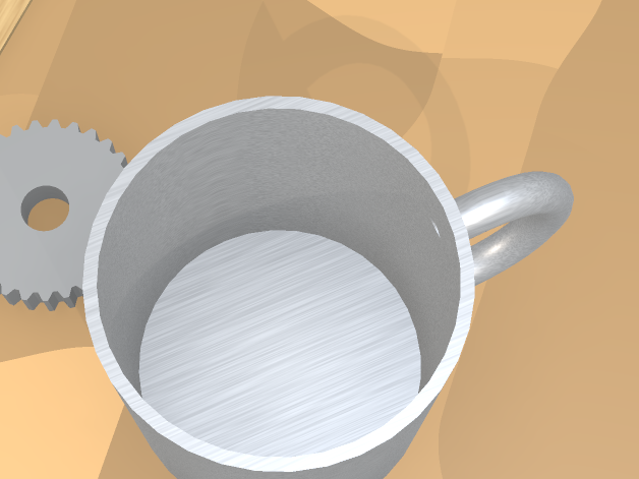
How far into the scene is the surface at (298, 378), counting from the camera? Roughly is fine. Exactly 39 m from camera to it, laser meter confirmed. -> It looks closer to 0.36 m, so I'd double-check that 39 m.
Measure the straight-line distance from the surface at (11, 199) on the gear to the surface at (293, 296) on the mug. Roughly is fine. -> 0.08 m
